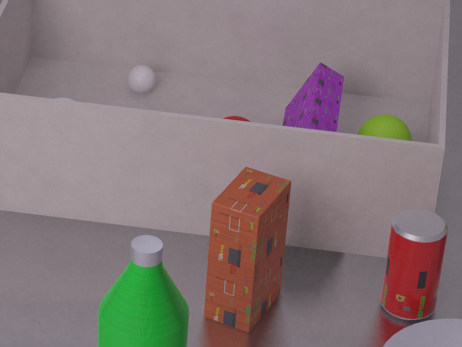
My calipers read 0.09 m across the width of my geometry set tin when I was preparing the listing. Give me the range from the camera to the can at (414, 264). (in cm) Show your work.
True size ≈ 6.5 cm
Edges: (386, 260), (441, 268)
Apparent size = √((441 - 386)² + (268 - 260)²) = 56 px
Focal length ≈ 1730 px
Depth = focal length · true size / apparent size = 1730 · 6.5 / 56 = 200.8 cm
